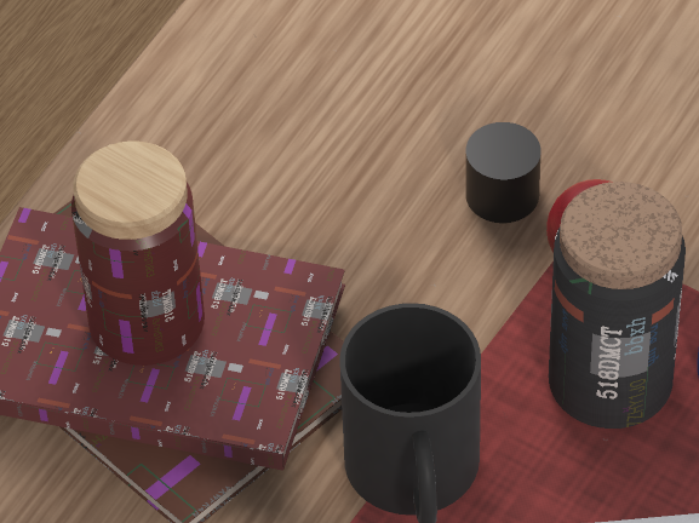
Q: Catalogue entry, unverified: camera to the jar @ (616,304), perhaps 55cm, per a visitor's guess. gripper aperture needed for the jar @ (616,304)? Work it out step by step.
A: Depth ≈ 178.9 cm
Edge pixels: (551, 301), (679, 308)
Size in pixels = √((679 - 551)² + (308 - 301)²) = 128 px
Focal length ≈ 3110 px
Real size = depth · size in pixels / focal length = 178.9 · 128 / 3110 = 7.4 cm
